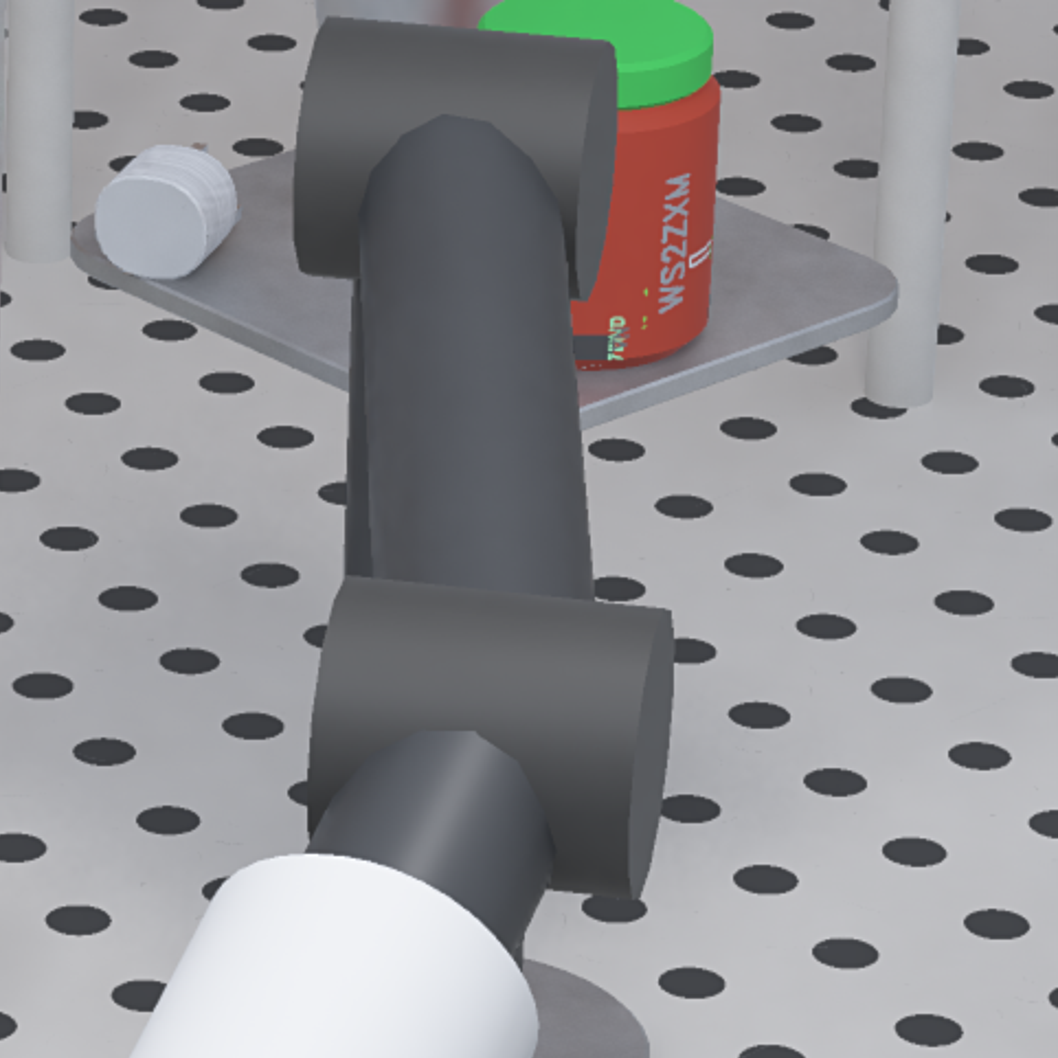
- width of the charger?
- 0.05 m
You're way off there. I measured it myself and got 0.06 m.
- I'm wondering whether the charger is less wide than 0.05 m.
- no
